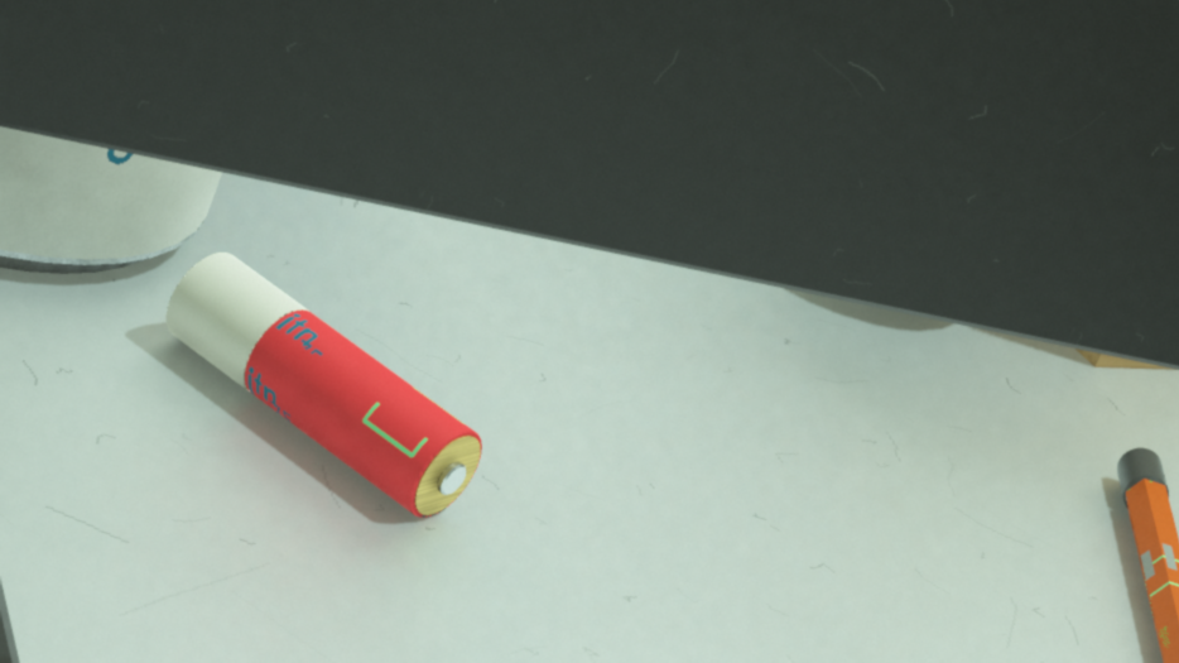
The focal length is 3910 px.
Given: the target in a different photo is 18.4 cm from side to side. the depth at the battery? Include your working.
True span ≈ 1.4 cm
Endpoints: (293, 424), (353, 342)
Span in pixels = √((353 - 293)² + (424 - 342)²) = 102 px
Depth = focal length × true span / span in pixels = 3910 × 1.4 / 102 = 53.7 cm
